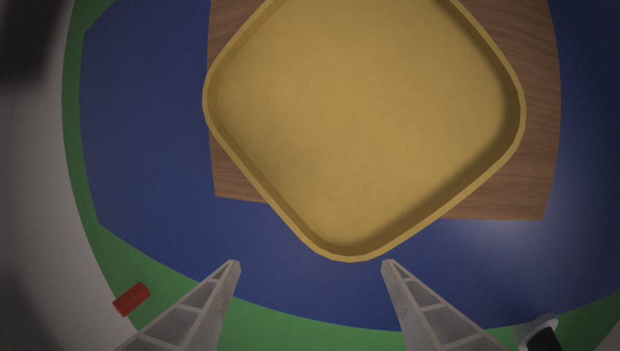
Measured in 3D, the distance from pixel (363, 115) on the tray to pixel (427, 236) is 13.7 centimeters.
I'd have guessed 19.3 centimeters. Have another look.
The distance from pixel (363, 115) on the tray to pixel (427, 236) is 13.7 centimeters.
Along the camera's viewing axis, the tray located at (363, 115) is 18.7 centimeters out.
